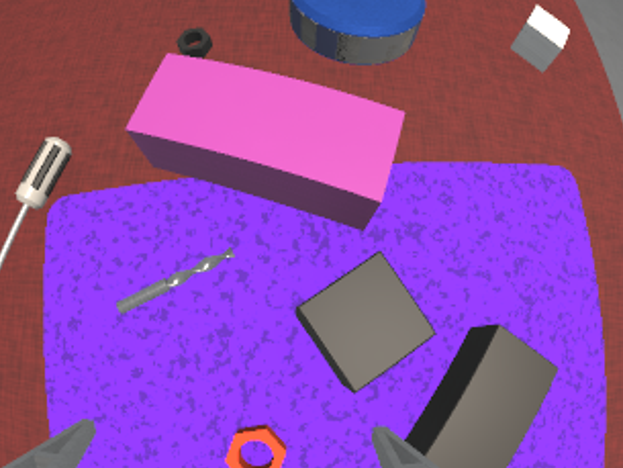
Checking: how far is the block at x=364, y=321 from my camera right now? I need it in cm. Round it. That's 16 cm.
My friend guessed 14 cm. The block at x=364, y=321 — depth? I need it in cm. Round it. I'd estimate 16 cm.
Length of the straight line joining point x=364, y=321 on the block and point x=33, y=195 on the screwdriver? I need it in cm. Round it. roughly 19 cm
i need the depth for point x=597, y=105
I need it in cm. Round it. Close to 25 cm.
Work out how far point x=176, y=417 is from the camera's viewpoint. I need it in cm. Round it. I'd say 18 cm.
